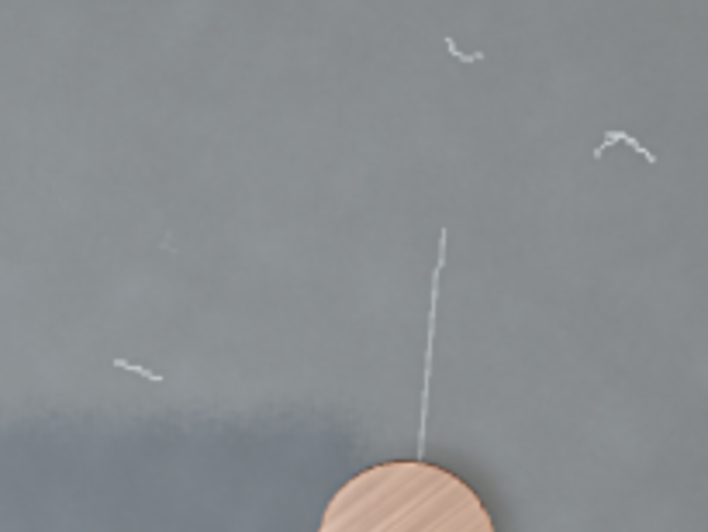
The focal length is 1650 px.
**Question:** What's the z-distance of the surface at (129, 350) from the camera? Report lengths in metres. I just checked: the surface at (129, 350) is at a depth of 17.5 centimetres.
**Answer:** 0.175 m

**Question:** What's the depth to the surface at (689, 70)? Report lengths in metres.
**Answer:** 0.168 m

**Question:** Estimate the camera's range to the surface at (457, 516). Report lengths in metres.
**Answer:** 0.172 m

